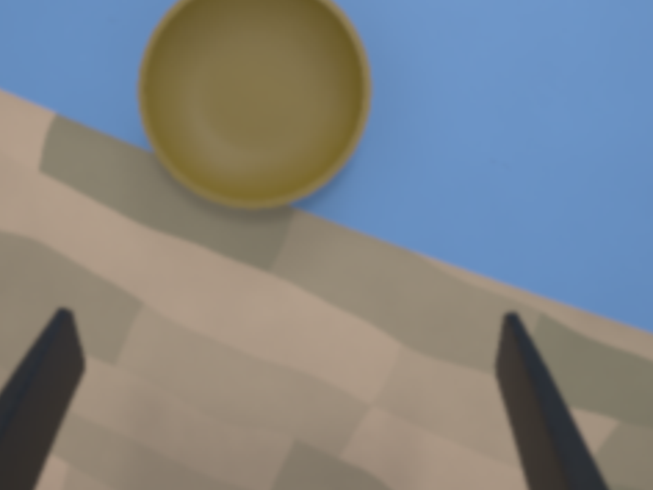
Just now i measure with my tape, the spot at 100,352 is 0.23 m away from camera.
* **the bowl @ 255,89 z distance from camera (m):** 0.206
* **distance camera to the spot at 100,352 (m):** 0.23
